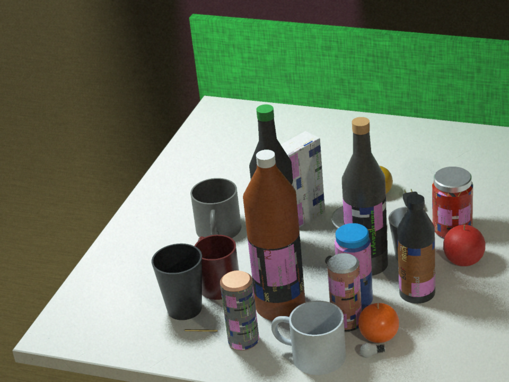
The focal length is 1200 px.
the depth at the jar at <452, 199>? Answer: Approx. 2.17 m
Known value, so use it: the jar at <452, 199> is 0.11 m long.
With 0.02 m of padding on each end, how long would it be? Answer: 0.15 m
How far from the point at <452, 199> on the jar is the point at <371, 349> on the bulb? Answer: Approx. 0.35 m
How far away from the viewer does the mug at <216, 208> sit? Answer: Approx. 2.17 m
